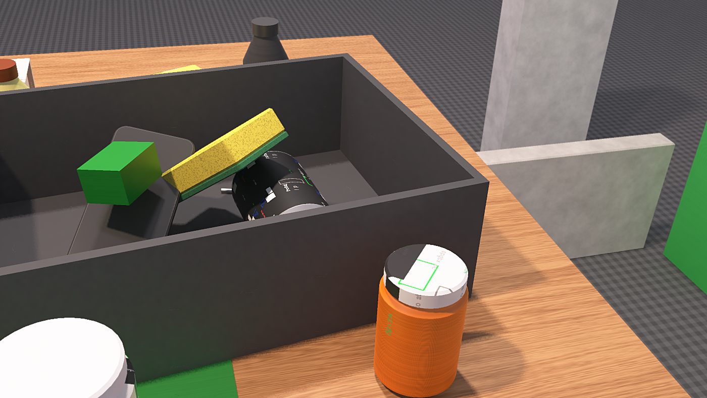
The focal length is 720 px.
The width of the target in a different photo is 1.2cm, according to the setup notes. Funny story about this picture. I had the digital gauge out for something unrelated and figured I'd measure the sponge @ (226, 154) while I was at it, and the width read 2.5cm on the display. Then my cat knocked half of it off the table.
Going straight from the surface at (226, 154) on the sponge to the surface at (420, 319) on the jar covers 17.5cm.
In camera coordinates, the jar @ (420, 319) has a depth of 38.5cm.
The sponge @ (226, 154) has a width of 2.5cm.
